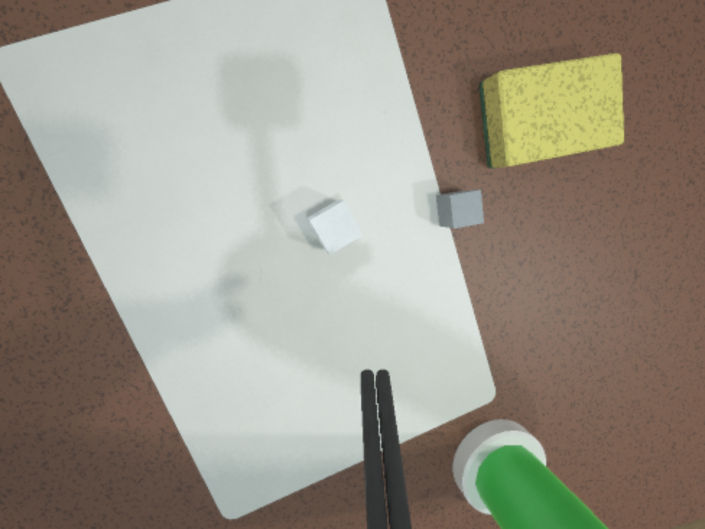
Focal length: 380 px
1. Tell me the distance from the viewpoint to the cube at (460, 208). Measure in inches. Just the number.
12.1
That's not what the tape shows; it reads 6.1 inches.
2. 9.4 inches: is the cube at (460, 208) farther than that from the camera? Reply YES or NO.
NO
